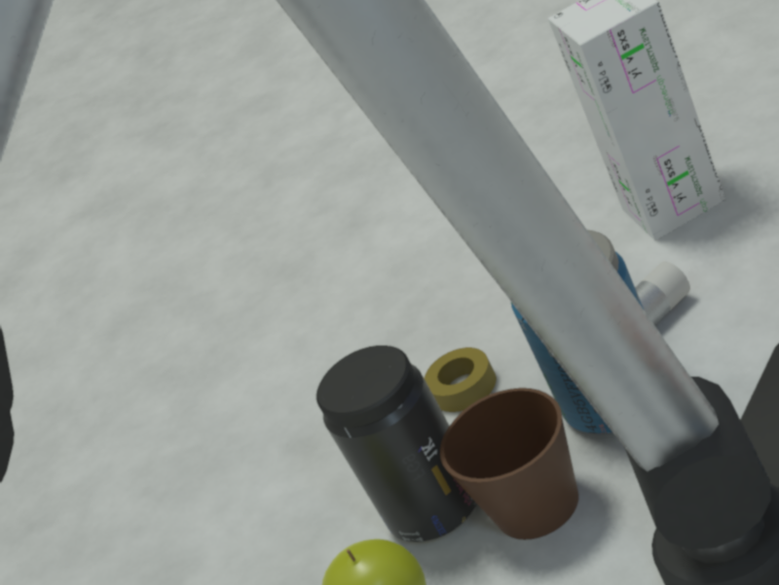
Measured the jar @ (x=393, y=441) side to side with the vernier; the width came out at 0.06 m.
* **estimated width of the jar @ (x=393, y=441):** 0.06 m.
